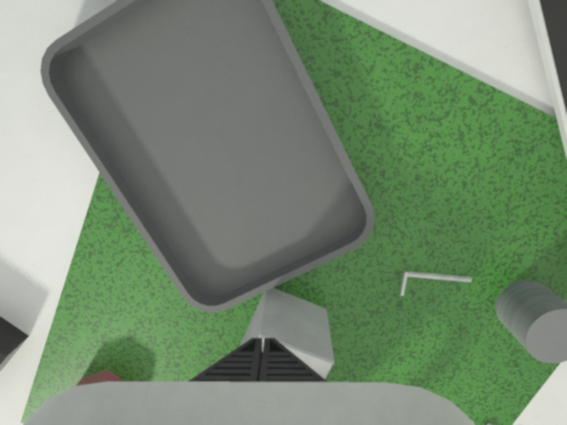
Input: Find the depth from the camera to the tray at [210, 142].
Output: 9.5 inches
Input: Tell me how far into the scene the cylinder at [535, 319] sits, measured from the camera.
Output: 9.2 inches
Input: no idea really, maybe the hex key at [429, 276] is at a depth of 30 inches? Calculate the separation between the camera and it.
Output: 10.3 inches
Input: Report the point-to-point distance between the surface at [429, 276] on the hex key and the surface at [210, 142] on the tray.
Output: 6.5 inches
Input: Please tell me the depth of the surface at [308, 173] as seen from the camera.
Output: 9.7 inches
